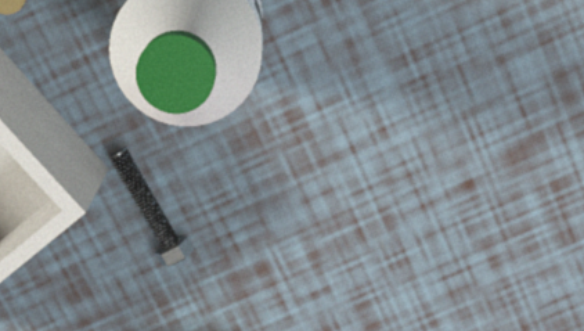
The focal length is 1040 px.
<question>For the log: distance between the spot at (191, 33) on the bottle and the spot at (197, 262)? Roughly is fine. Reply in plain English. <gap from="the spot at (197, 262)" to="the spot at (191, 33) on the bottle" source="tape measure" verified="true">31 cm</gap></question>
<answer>From the spot at (191, 33) on the bottle to the spot at (197, 262) it is 31 cm.</answer>
